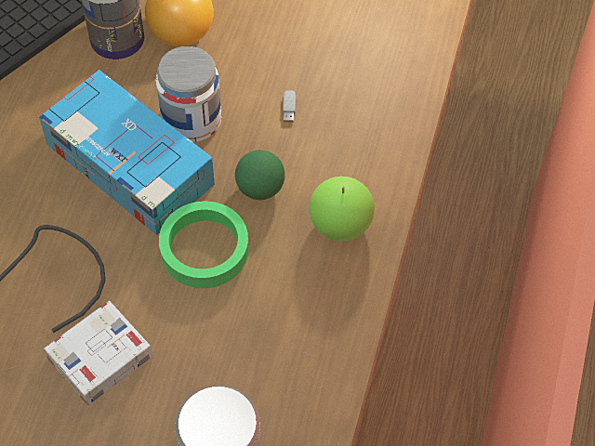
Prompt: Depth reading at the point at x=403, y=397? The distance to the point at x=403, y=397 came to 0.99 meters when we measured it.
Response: 0.99 meters.

